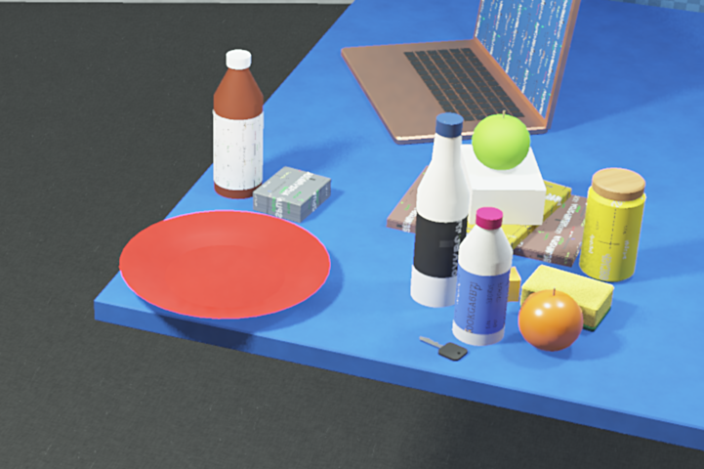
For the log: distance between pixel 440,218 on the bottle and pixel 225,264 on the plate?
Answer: 0.9 ft
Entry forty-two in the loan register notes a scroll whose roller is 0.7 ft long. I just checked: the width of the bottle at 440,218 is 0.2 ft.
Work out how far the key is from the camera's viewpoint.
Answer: 5.9 ft
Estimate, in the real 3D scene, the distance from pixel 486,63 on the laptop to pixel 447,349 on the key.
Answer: 2.8 ft
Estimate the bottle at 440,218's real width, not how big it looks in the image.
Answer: 0.2 ft
